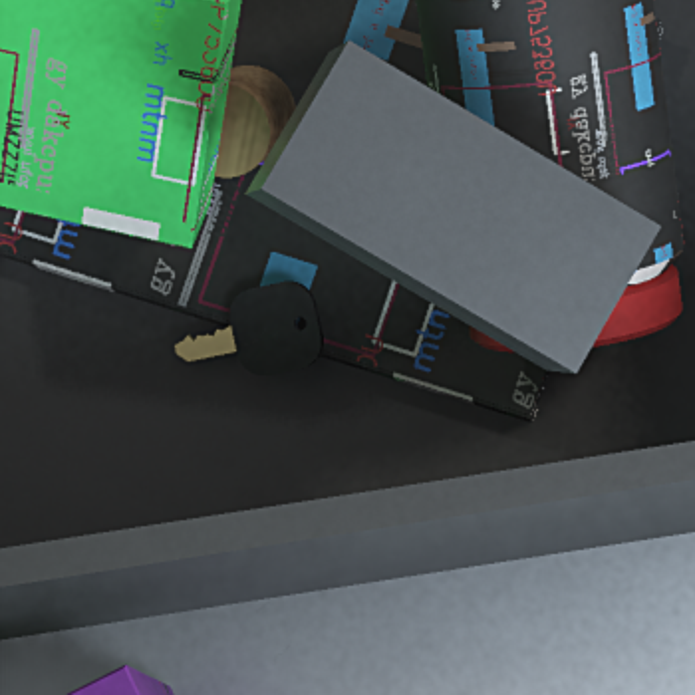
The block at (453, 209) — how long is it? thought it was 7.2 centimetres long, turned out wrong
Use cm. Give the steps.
Depth ≈ 114.8 cm
Edge pixels: (292, 114), (614, 302)
Size in pixels = √((614 - 292)² + (302 - 114)²) = 373 px
Focal length ≈ 4340 px
True size = depth · size in pixels / focal length = 114.8 · 373 / 4340 = 9.9 cm
